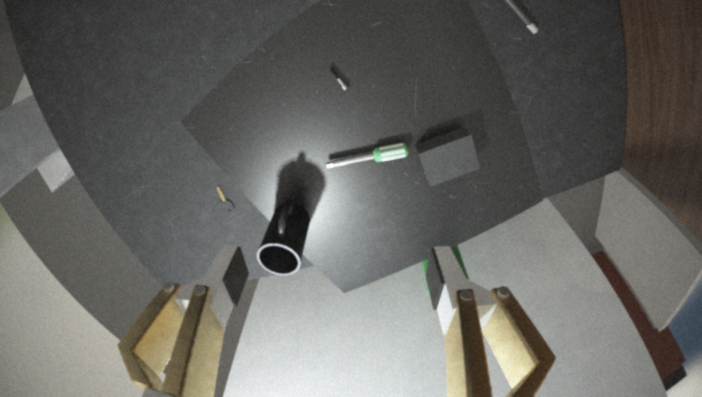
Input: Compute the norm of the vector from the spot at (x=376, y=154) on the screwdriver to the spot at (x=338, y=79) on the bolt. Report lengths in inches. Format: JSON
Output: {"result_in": 4.5}
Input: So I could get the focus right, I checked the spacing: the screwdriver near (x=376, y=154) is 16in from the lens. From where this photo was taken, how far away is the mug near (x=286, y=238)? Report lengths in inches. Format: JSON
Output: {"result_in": 16.1}
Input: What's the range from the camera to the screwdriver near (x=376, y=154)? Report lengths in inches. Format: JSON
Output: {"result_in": 16}
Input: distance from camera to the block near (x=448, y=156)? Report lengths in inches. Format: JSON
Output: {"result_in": 15.3}
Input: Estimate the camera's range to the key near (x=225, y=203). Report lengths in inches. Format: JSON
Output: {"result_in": 19}
